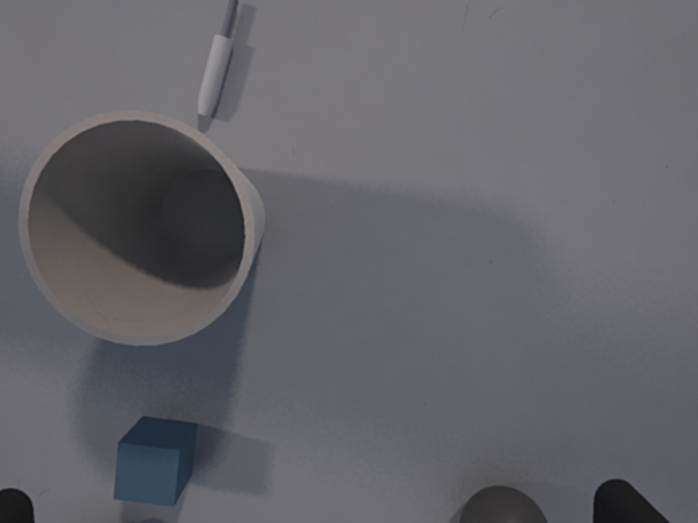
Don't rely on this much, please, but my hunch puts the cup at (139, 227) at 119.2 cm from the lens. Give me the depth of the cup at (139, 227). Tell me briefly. Looks like 22.6 cm.
